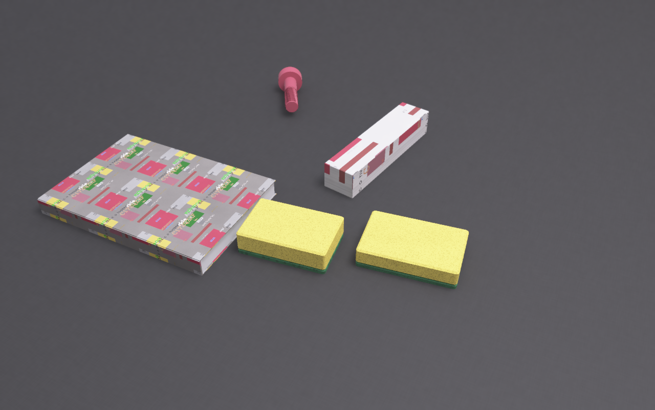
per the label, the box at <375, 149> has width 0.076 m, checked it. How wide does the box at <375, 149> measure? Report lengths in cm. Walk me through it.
True span ≈ 7.6 cm (given)
There's nothing to calculate: the width is 7.6 cm.
